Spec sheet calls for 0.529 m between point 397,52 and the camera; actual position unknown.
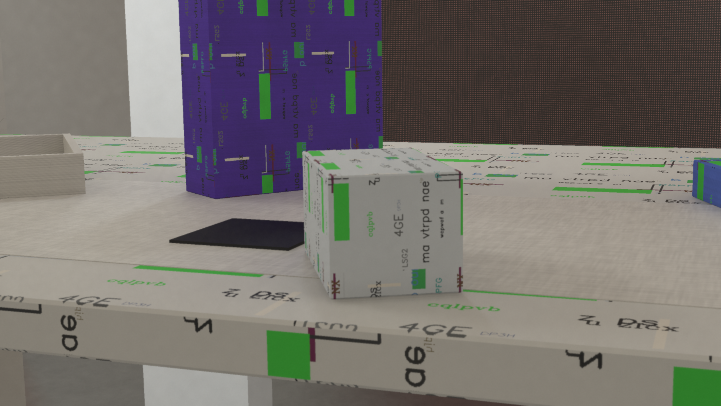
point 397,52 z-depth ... 4.837 m.
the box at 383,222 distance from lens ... 0.51 m.
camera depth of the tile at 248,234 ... 0.679 m.
